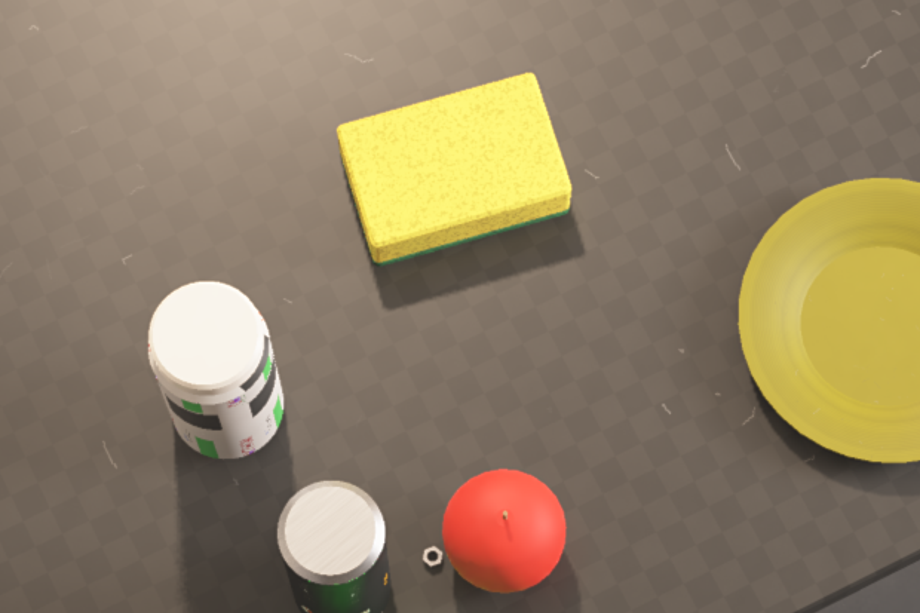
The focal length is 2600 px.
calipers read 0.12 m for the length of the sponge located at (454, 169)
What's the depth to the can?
About 1.33 m.
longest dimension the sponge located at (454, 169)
0.12 m.
